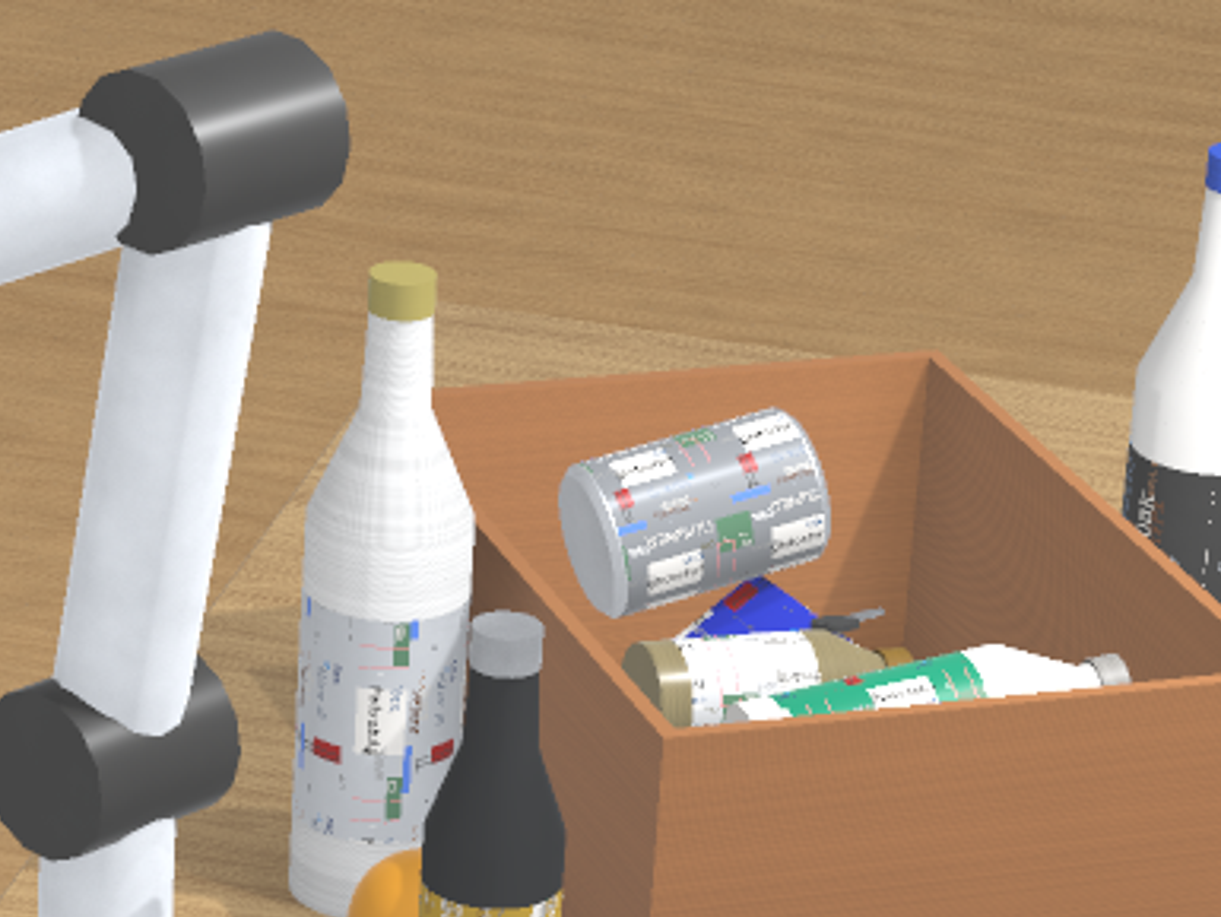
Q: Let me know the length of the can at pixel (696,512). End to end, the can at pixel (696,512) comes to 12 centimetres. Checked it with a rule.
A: 12 centimetres
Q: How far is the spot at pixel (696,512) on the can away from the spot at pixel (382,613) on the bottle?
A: Approximately 17 centimetres
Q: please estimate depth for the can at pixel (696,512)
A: Approximately 273 centimetres
